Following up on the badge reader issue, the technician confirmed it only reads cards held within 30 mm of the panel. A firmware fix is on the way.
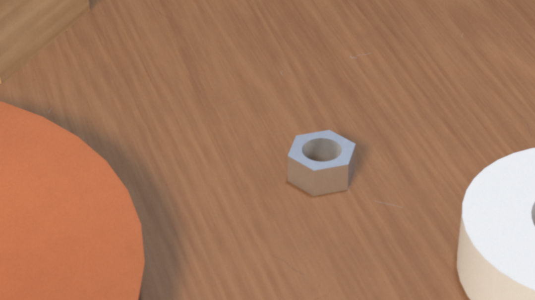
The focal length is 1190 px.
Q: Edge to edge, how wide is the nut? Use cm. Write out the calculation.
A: Distance from the camera ≈ 36.9 cm
Edge pixels: (287, 162), (354, 162)
Span in pixels = 354 − 287 = 67 px
Actual span = distance from the camera × span in pixels ÷ focal length = 36.9 × 67 ÷ 1190 = 2.1 cm
